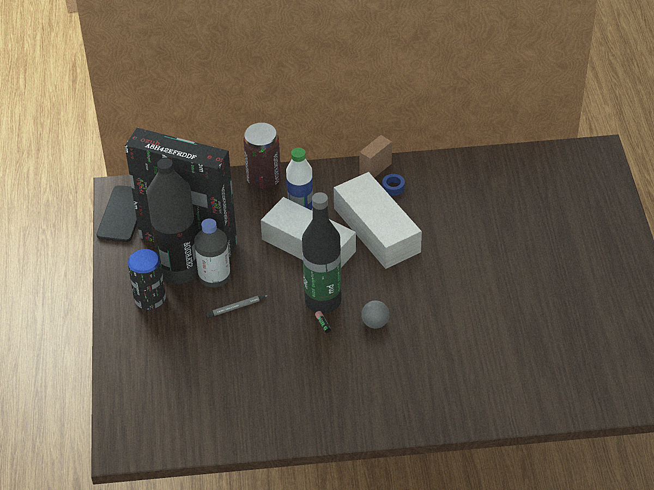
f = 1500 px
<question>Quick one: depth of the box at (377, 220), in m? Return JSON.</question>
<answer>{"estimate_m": 3.17}</answer>
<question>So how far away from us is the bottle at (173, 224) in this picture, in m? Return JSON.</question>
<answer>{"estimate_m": 3.01}</answer>
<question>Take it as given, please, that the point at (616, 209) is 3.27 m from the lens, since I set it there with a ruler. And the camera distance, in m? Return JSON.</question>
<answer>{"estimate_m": 3.27}</answer>
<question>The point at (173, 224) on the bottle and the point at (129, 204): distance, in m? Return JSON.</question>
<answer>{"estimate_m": 0.31}</answer>
